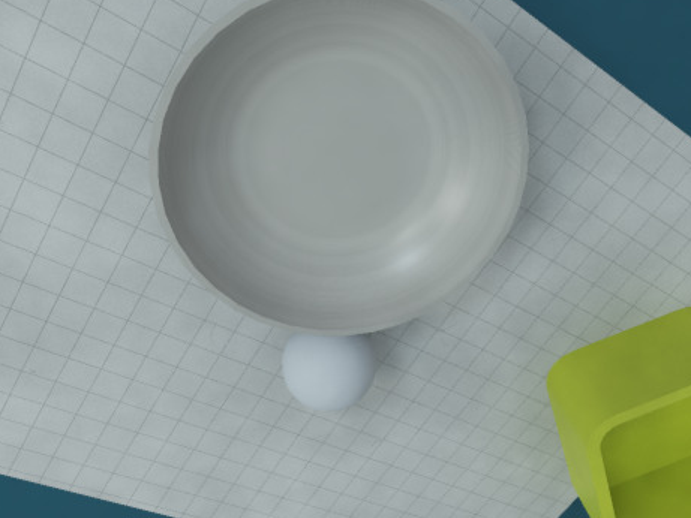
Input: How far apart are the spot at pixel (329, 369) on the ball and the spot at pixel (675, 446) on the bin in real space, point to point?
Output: 0.247 m.
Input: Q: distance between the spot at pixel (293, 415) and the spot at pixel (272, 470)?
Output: 0.039 m.
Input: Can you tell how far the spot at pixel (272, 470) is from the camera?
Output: 0.353 m.
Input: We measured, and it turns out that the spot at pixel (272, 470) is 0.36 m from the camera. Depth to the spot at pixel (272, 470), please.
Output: 0.36 m.
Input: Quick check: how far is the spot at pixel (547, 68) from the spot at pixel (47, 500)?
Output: 0.325 m.
